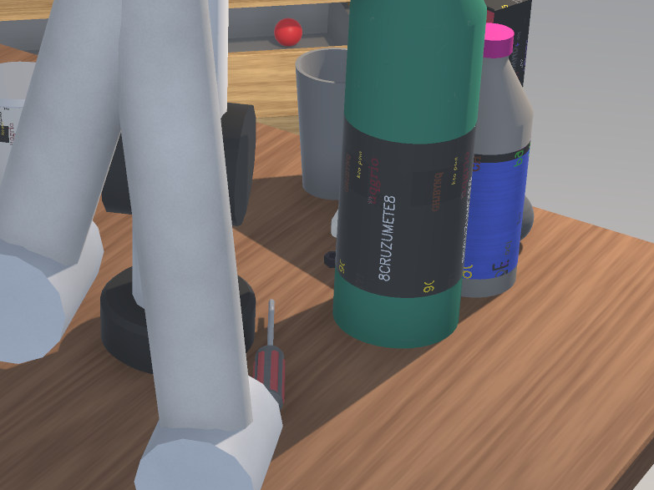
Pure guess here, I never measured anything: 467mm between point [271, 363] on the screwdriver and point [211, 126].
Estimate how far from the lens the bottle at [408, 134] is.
1281mm
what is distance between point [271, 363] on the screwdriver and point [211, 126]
499mm
